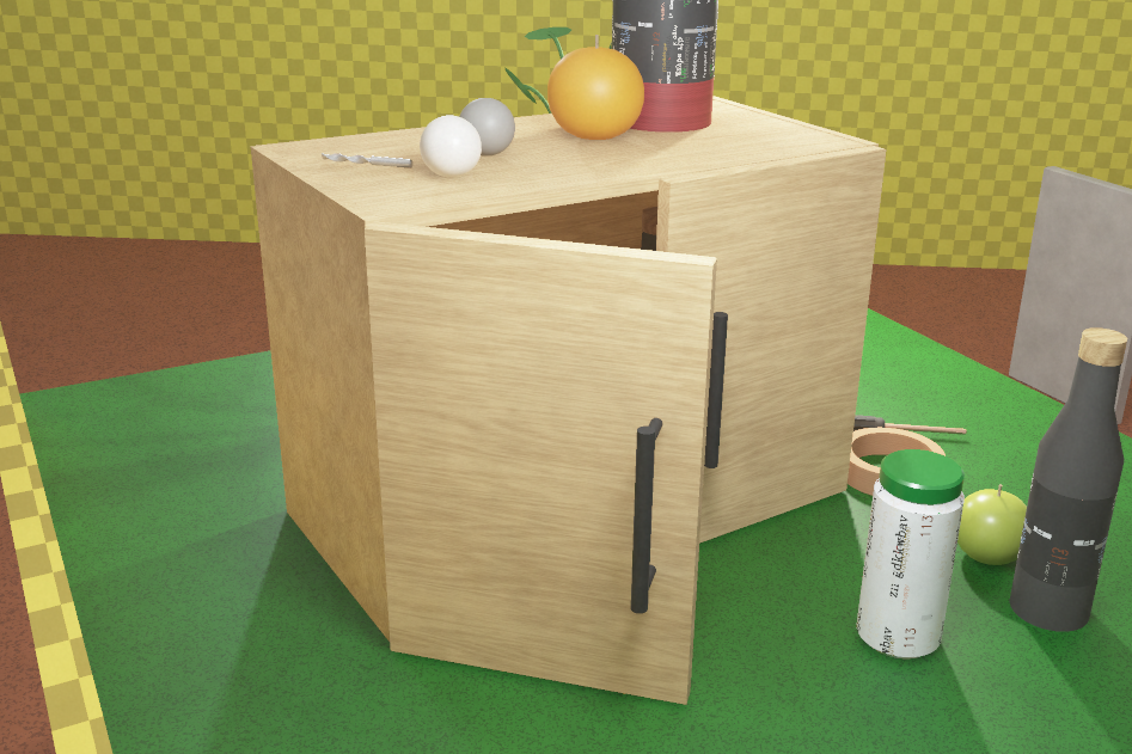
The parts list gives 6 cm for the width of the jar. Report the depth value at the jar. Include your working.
True span ≈ 6.0 cm (your figure)
Opposite edges: (866, 546), (952, 560)
Span in the image = √((952 − 866)² + (560 − 546)²) = 87 px
Focal length ≈ 1190 px
Distance from the camera = focal length × true span ÷ span in the image = 1190 × 6.0 ÷ 87 = 82.1 cm
